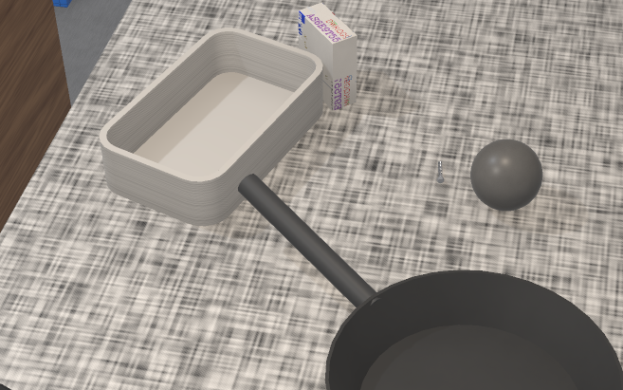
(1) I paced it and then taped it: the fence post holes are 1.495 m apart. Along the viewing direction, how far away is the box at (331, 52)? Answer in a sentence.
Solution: The distance between the lens and the box at (331, 52) is 1.314 m.
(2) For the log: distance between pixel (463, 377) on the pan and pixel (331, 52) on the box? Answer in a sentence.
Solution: Taking depth into account, pixel (463, 377) on the pan and pixel (331, 52) on the box are 0.39 m apart.
